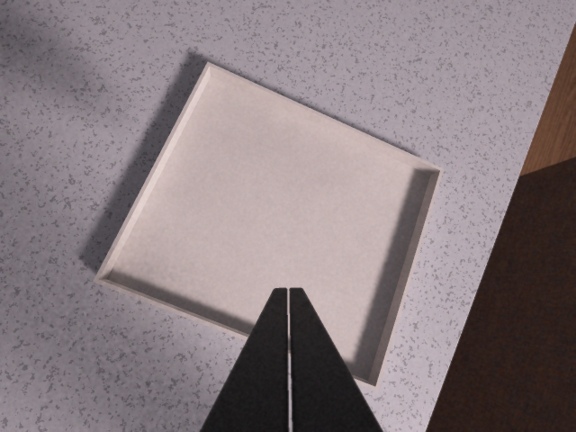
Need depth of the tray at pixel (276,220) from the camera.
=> 27 cm.
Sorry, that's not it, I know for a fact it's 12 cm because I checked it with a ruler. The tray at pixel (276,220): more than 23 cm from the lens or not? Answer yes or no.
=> No.
